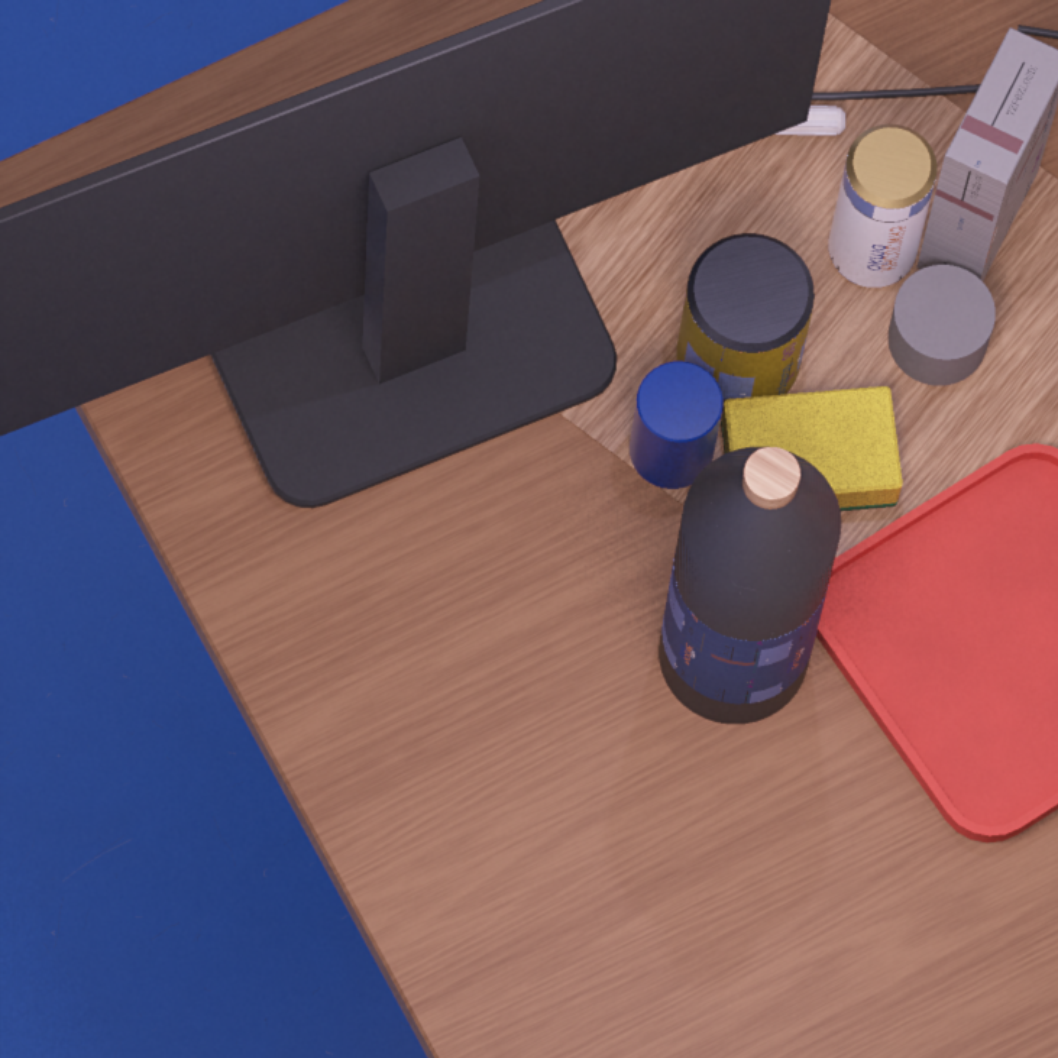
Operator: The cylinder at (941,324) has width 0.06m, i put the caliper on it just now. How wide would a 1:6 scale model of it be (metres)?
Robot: 0.01m
